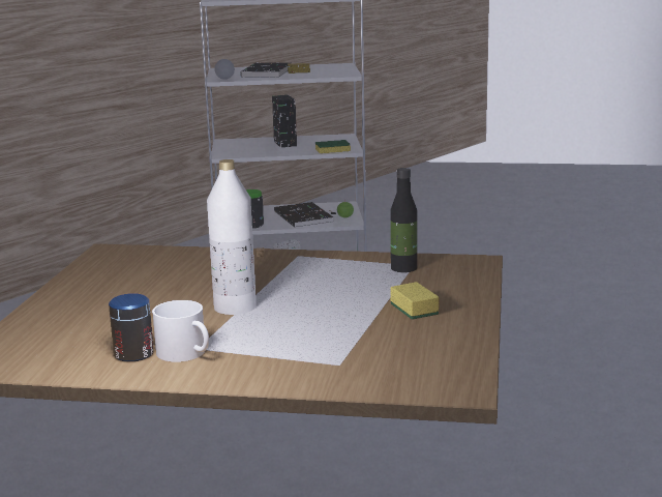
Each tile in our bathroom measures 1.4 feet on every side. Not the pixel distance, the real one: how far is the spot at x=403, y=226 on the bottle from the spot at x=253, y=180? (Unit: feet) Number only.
10.8

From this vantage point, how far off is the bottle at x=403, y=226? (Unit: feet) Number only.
7.6

